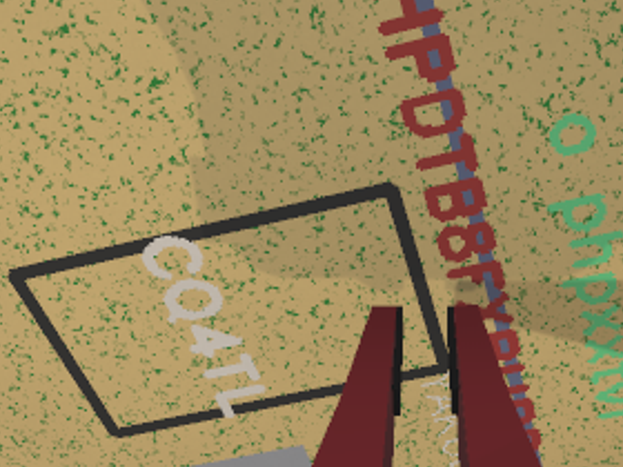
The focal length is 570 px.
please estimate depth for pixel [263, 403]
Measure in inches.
Depth: 5.6 inches.

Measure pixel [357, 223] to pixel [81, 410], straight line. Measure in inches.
They're about 3.3 inches apart.

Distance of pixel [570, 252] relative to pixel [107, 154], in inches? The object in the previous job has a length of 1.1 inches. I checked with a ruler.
Roughly 3.7 inches in a straight line.

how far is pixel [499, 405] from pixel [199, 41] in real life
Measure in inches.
roughly 3.1 inches

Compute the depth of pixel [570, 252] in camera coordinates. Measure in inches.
Roughly 4.3 inches.

